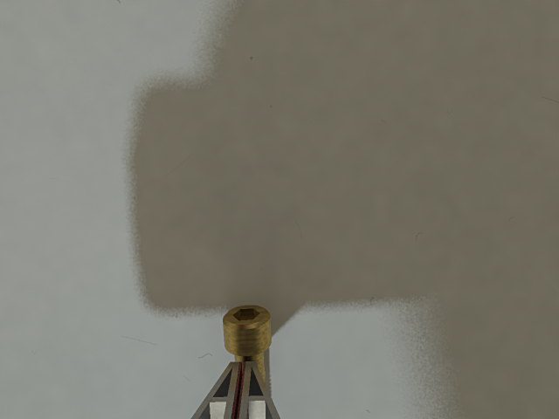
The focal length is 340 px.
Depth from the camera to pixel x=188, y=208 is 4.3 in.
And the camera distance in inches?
4.3
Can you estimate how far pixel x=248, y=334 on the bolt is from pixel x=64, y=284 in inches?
2.5
